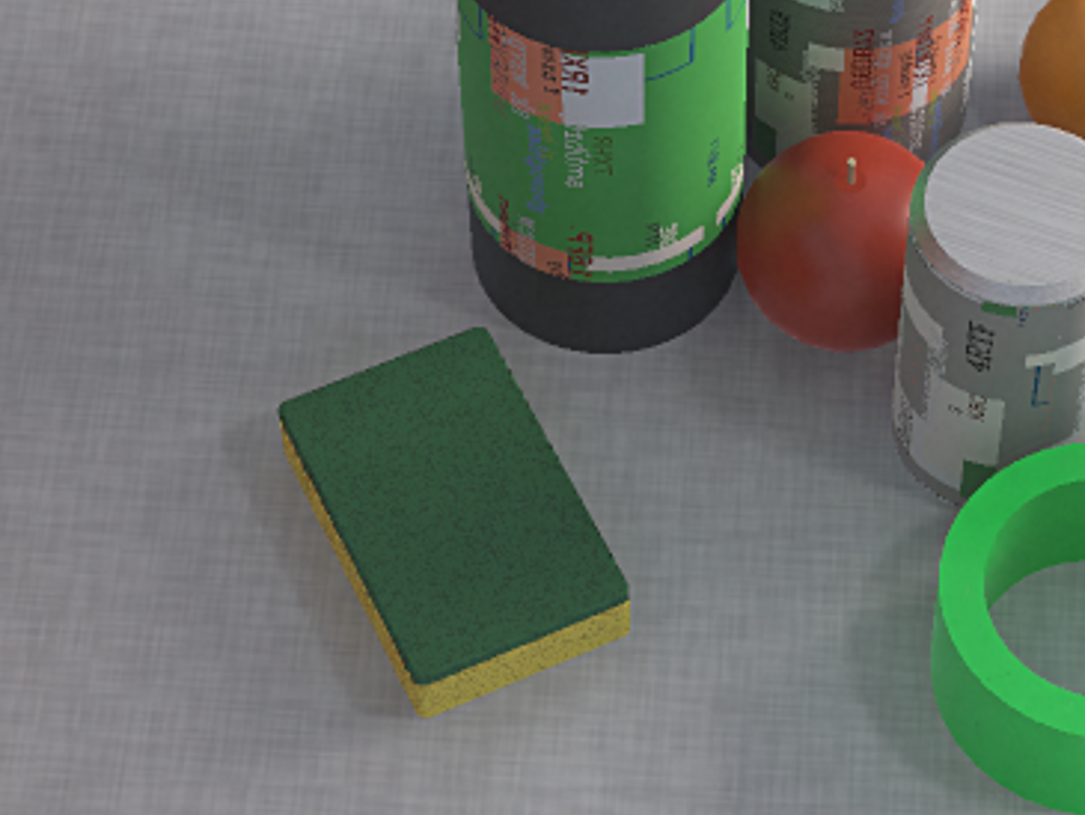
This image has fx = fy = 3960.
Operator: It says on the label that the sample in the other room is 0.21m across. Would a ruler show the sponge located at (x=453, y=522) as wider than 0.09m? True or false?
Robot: False.
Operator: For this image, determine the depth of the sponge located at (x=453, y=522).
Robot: About 1.2m.
